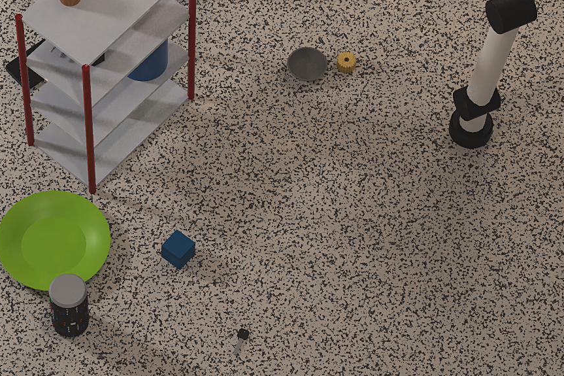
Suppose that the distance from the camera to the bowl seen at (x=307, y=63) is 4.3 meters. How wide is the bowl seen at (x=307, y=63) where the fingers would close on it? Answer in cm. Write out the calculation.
Depth = 430.0 cm (given)
Endpoints: (287, 64), (327, 64)
Apparent size = 327 - 287 = 40 px
Focal length ≈ 2240 px
Real size = depth × apparent size / focal length = 430.0 × 40 / 2240 = 7.7 cm
